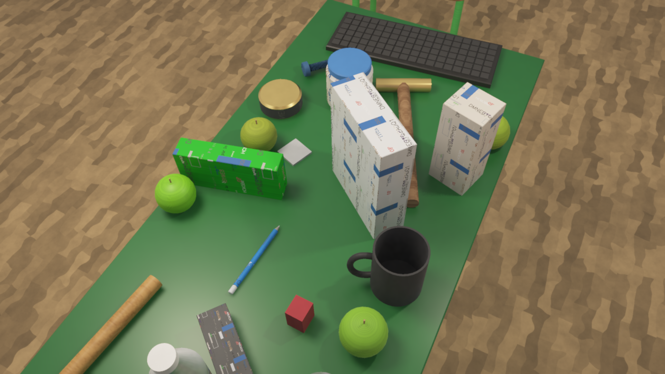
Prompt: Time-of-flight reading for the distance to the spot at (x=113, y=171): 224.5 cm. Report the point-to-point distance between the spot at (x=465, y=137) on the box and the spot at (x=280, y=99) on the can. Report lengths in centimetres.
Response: about 41.8 cm

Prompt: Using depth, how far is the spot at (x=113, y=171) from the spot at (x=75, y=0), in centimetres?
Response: about 128.9 cm

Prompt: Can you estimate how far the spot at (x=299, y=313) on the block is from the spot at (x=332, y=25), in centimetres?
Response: about 79.1 cm

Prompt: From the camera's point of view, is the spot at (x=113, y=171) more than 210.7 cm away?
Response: yes

